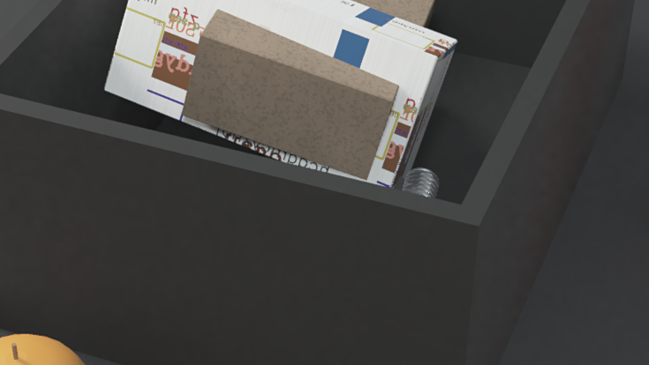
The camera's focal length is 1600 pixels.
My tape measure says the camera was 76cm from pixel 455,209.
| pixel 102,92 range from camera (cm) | 98.5 |
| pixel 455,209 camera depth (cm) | 76 |
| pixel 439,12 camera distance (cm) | 114.3 |
